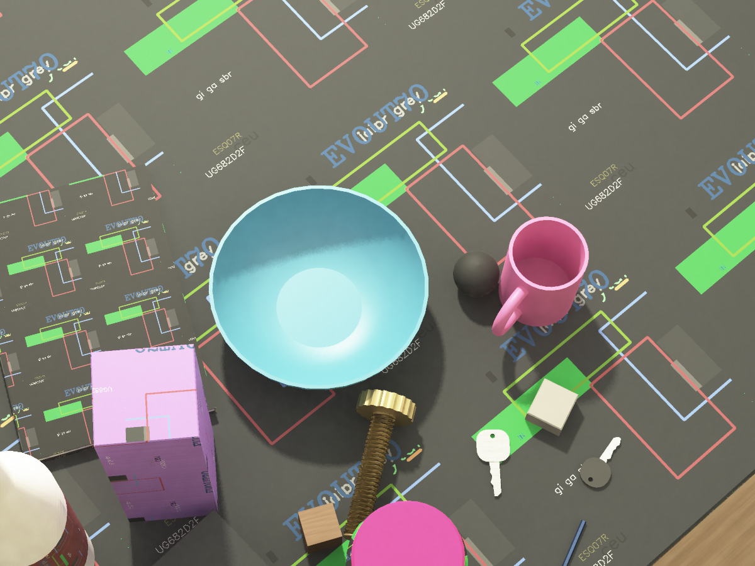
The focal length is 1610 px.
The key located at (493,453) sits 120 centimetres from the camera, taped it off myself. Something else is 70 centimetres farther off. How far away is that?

That comes to 190 centimetres.

